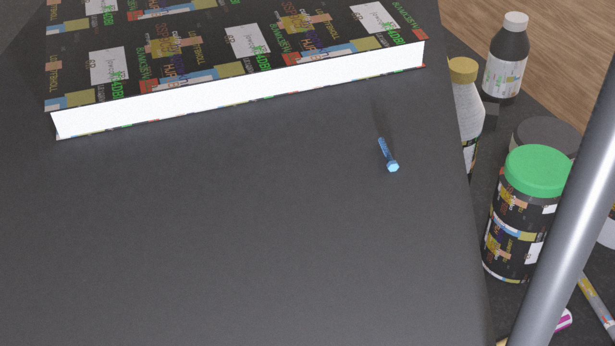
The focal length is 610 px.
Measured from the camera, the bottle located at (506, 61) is 0.8 m away.
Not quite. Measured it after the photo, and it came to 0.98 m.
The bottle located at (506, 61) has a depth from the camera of 0.98 m.
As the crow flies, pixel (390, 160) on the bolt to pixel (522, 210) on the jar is 0.4 m.
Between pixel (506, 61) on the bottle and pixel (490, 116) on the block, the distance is 0.09 m.
